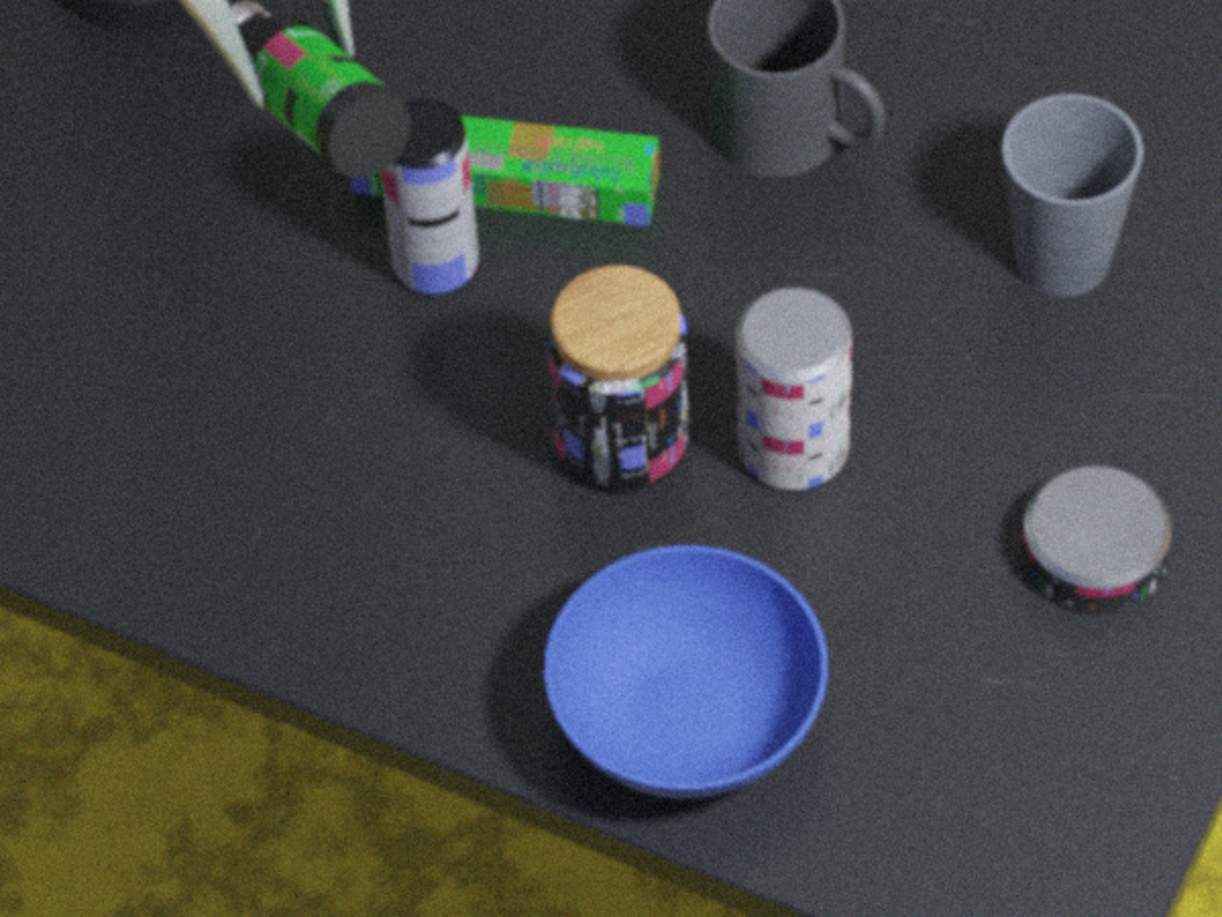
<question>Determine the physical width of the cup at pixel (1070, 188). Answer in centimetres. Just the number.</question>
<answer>7</answer>
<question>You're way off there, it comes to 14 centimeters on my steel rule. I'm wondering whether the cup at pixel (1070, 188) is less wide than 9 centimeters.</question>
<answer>nope</answer>
